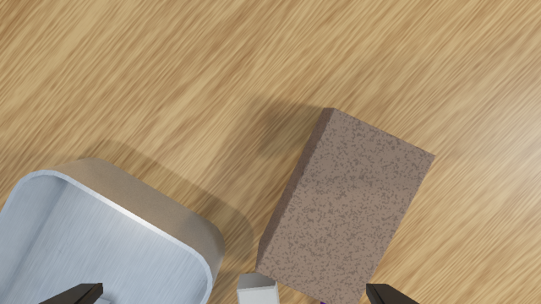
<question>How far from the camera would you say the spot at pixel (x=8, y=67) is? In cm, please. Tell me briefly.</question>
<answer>28.9 cm from the camera.</answer>
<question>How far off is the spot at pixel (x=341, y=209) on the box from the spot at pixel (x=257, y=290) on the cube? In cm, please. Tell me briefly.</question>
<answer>About 9.1 cm.</answer>
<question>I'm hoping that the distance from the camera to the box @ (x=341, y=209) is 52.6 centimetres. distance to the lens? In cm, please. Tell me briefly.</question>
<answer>Maybe 23.9 cm.</answer>
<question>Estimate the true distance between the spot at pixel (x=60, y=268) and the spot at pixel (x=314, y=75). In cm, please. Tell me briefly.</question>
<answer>Estimated: 25.1 cm.</answer>
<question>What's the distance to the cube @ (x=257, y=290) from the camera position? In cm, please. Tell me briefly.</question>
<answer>It's 27.6 cm away.</answer>
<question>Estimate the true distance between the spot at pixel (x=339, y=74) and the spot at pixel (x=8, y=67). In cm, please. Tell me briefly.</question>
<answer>Somewhere around 25 cm.</answer>
